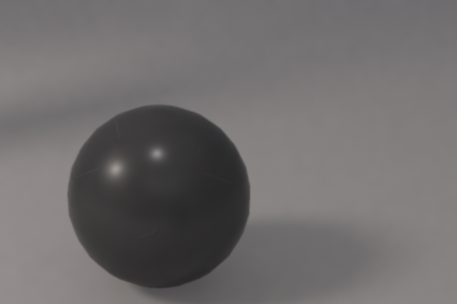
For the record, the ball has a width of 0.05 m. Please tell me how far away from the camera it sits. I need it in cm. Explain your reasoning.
Real size = 5.0 cm (your figure)
Edges: (67, 196), (249, 196)
Size in the image = 249 - 67 = 182 px
Focal length ≈ 700 px
Depth = focal length · real size / size in the image = 700 · 5.0 / 182 = 19.2 cm
